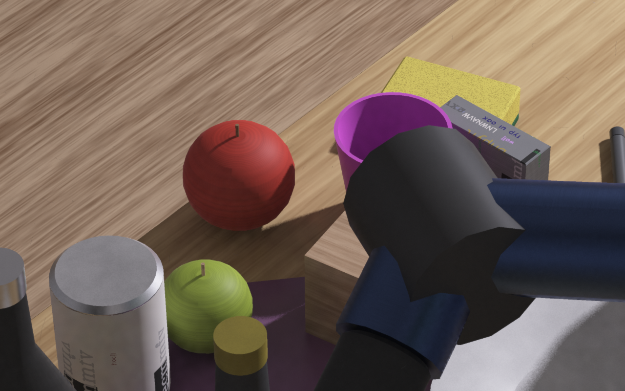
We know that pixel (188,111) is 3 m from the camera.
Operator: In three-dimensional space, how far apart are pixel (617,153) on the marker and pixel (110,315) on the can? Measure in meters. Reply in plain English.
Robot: Straight line: 0.45 m.
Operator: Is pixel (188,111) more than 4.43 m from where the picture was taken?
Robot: No
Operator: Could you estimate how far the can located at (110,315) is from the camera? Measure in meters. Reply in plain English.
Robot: The depth is 1.55 m.
